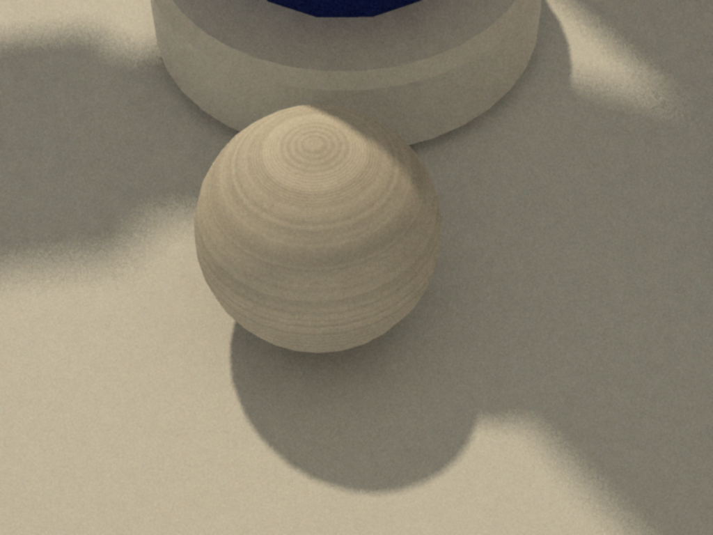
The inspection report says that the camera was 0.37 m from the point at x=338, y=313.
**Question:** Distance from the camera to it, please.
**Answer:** You said it's 0.37 m.

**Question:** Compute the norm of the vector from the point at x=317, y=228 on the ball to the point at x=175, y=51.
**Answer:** Straight line: 0.121 m.

